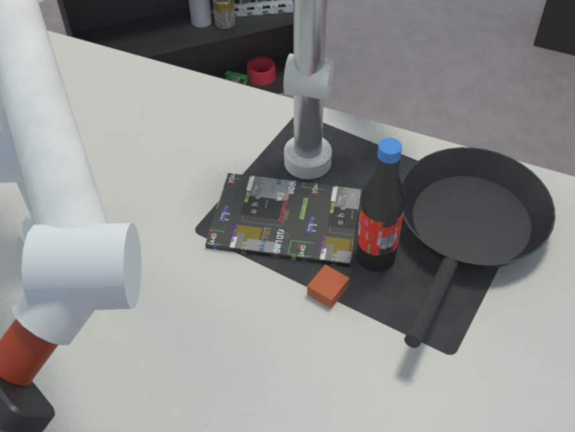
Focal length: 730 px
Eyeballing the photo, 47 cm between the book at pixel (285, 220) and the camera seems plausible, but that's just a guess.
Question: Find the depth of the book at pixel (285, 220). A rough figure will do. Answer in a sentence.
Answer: The camera is 113 cm from the book at pixel (285, 220).

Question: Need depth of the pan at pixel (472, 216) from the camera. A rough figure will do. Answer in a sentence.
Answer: It's 114 cm away.

